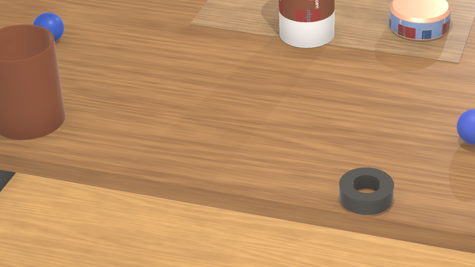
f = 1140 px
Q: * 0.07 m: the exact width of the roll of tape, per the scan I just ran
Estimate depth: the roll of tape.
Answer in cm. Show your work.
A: True span = 7.0 cm (as stated)
Edges: (339, 191), (393, 191)
Apparent span = 393 − 339 = 54 px
Distance from the camera = focal length × true span / apparent span = 1140 × 7.0 / 54 = 147.8 cm
